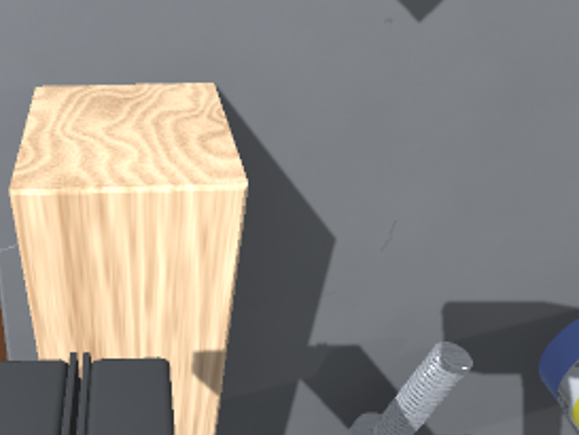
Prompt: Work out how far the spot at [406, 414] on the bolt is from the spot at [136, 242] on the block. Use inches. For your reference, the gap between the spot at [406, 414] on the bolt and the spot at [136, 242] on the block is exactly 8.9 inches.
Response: I get 8.9 inches.

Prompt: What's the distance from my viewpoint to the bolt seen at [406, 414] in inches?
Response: 13.3 inches from the camera.

